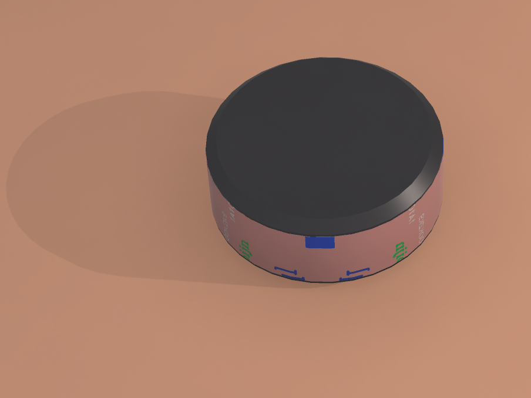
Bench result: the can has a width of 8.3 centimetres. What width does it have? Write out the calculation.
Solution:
True size = 8.3 cm (given)
There's nothing to calculate: the width is 8.3 cm.
